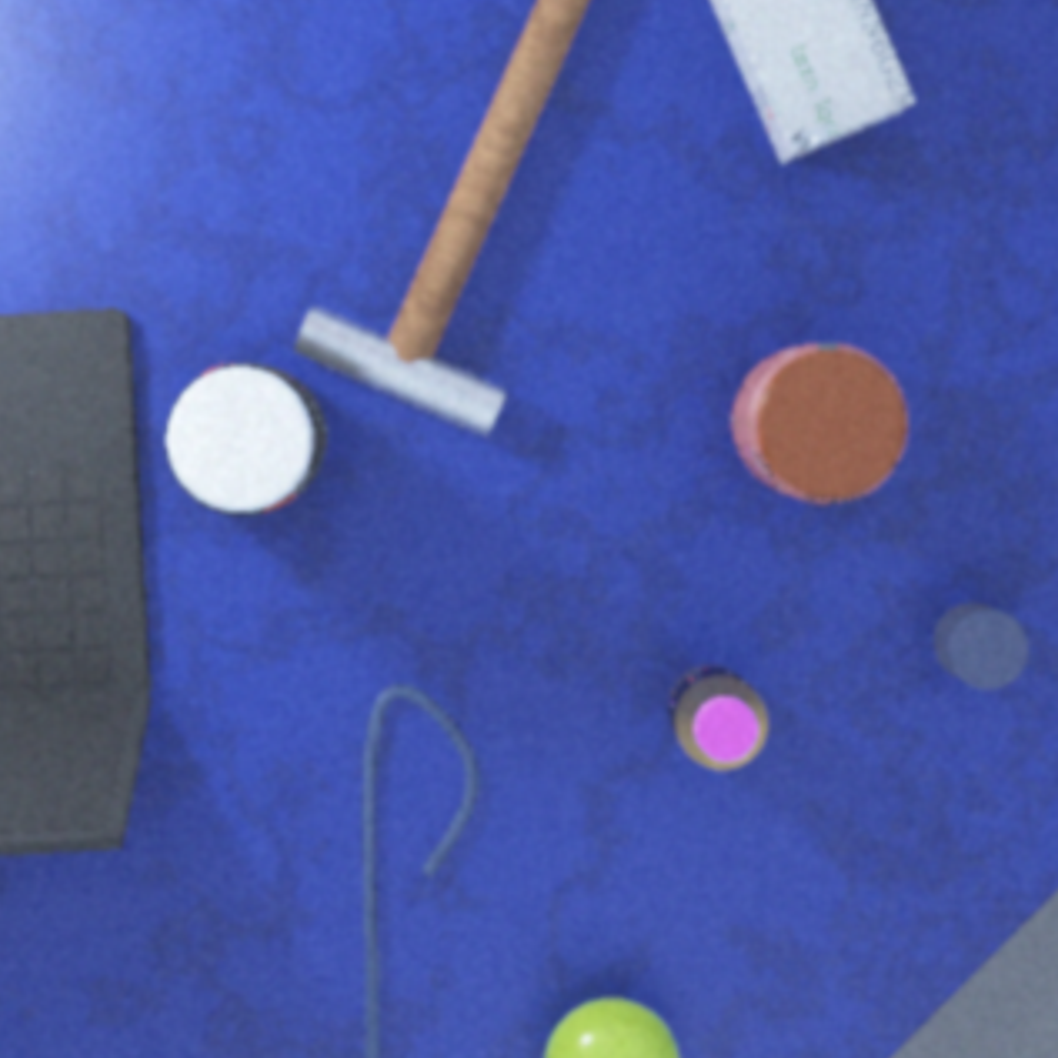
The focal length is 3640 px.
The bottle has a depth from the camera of 1.78 m.
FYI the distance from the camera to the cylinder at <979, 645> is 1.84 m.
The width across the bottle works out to 0.04 m.
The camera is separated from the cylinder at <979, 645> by 1.84 m.
